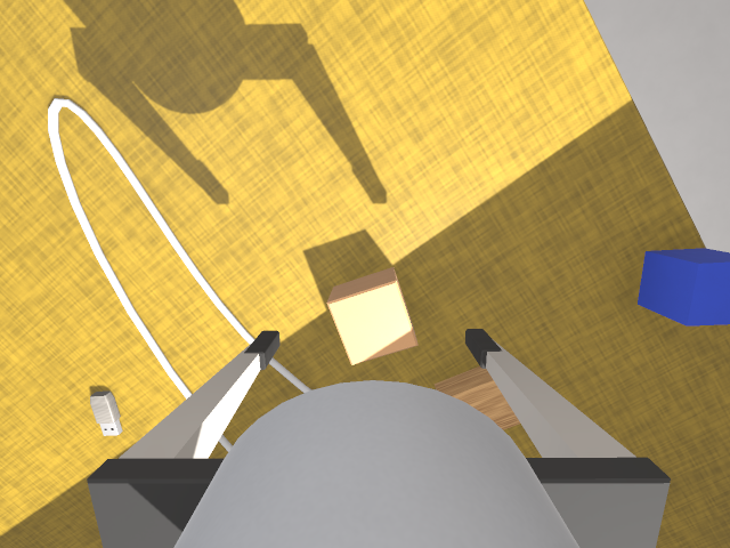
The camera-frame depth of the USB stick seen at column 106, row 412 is 244mm.
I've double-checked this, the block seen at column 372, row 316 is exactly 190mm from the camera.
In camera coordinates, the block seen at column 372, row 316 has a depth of 190mm.
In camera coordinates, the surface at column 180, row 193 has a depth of 210mm.
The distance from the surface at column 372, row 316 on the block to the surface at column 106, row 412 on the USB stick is 219mm.
